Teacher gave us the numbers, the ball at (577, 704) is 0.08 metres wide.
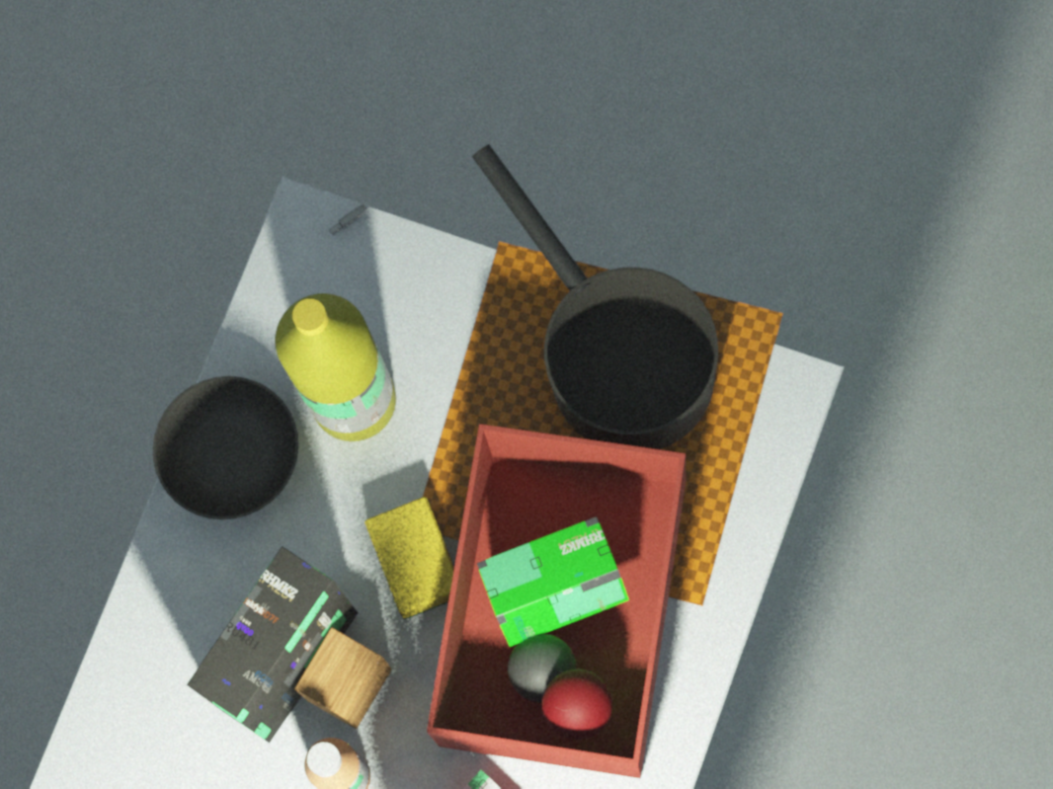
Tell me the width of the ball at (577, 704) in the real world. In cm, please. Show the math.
Actual size = 8.0 cm (given)
Answer: 8.0 cm
